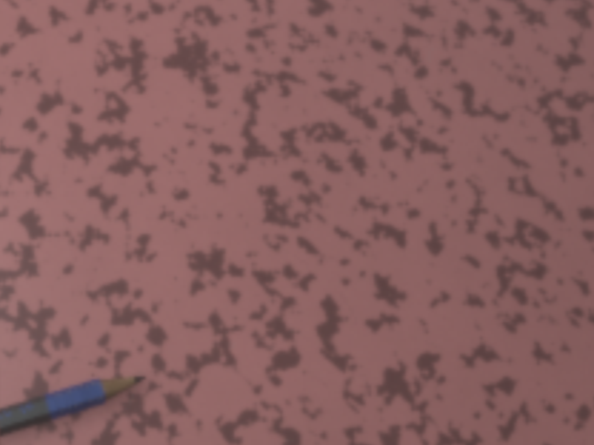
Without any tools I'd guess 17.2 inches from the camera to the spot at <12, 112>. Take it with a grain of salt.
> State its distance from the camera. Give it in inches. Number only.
13.5
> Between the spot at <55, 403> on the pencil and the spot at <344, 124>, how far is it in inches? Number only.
6.3
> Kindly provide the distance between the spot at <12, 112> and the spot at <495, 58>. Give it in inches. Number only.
8
